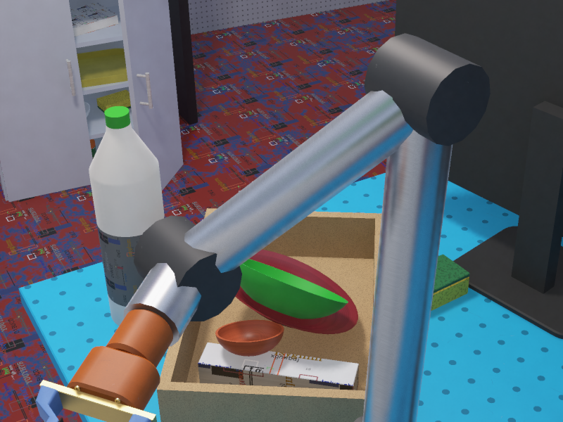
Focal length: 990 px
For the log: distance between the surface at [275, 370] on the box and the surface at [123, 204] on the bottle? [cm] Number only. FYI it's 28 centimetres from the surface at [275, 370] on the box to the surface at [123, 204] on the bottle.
28
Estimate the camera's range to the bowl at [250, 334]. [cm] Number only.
127.5
